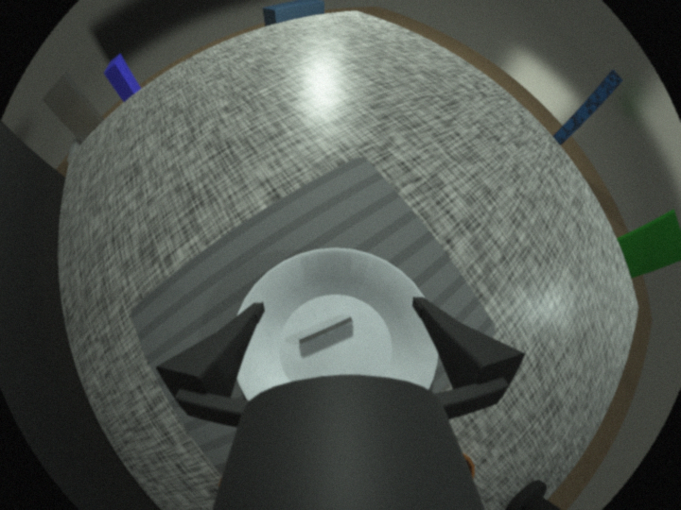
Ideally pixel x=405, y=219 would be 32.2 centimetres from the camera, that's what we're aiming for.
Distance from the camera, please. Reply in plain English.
Pixel x=405, y=219 sits about 24.7 centimetres away.
